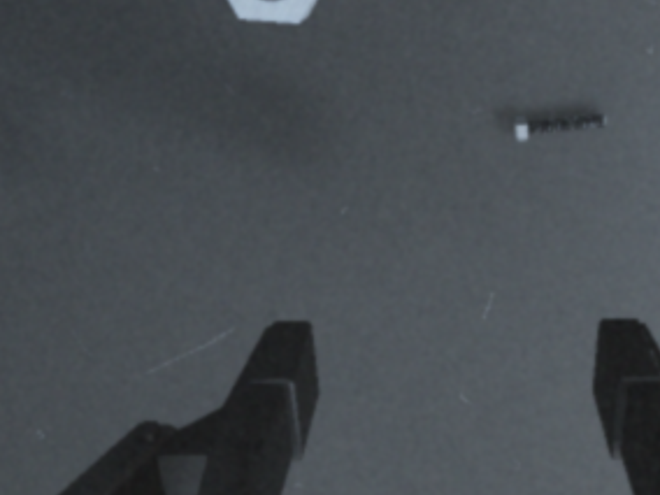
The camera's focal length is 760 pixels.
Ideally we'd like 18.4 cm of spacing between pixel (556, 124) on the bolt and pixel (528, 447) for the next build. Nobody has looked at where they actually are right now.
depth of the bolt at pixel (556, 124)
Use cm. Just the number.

20.4

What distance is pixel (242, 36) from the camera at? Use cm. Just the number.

21.1

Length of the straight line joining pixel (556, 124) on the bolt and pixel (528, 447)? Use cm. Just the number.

11.6

